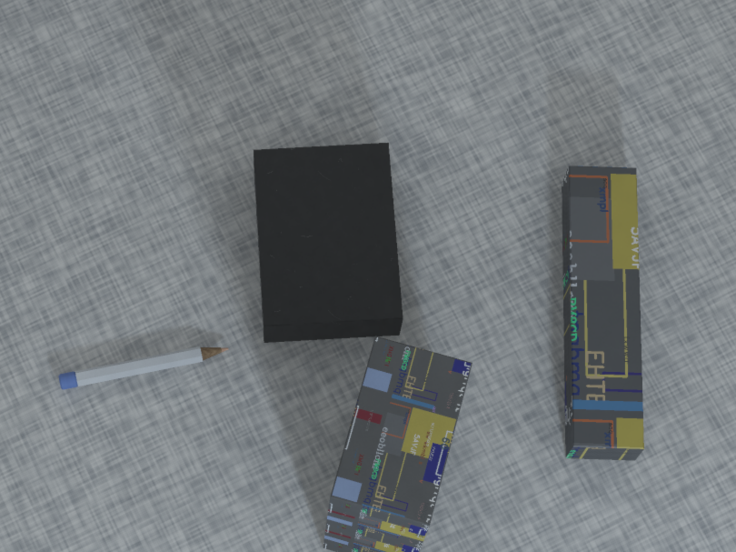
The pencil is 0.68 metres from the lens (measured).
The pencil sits 0.68 metres from the camera.
